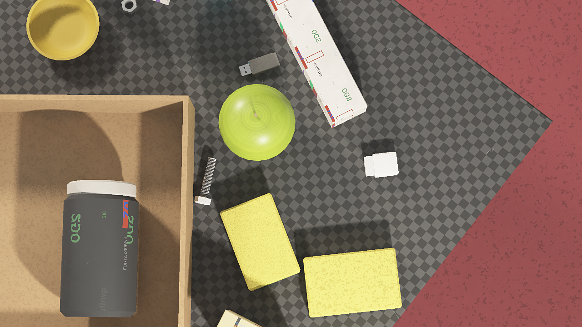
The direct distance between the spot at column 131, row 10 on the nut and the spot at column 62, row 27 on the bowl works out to 0.08 meters.
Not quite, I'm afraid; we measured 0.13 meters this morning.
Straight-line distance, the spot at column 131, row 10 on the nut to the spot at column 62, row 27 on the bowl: 0.13 meters.
